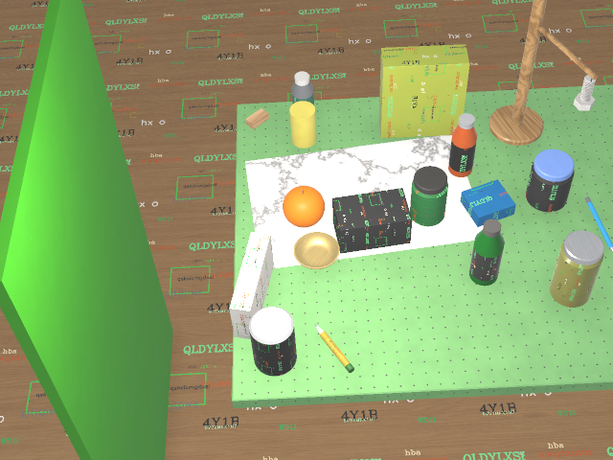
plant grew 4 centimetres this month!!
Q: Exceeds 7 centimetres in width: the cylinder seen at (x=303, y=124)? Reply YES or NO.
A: NO
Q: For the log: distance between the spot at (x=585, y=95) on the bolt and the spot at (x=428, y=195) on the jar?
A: Just about 33 centimetres.
